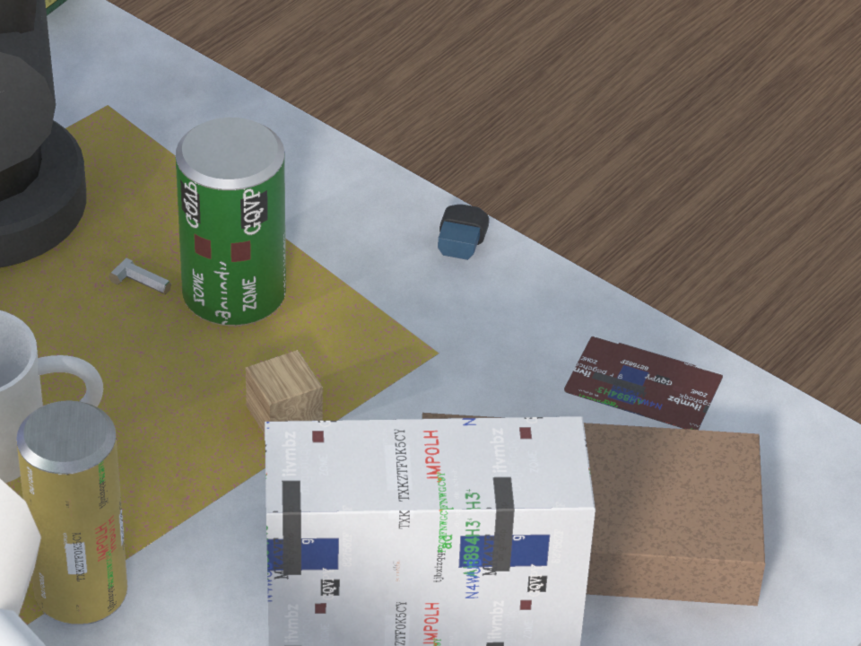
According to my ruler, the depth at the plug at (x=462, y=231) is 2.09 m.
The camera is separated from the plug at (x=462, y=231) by 2.09 m.
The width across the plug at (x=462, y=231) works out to 0.04 m.
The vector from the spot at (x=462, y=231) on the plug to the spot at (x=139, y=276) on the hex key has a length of 0.26 m.
